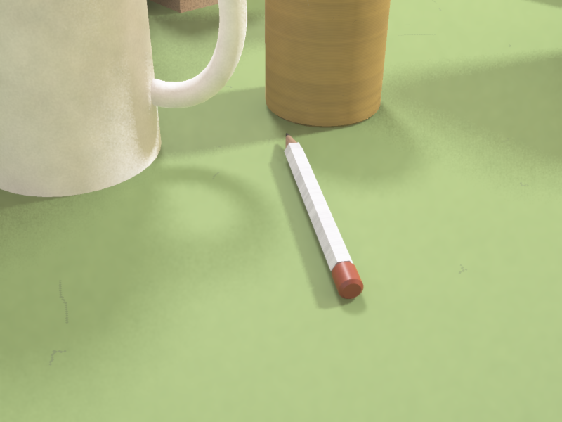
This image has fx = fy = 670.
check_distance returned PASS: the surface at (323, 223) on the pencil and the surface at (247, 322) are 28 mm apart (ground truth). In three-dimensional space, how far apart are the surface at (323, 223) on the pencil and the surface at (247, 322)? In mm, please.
28 mm
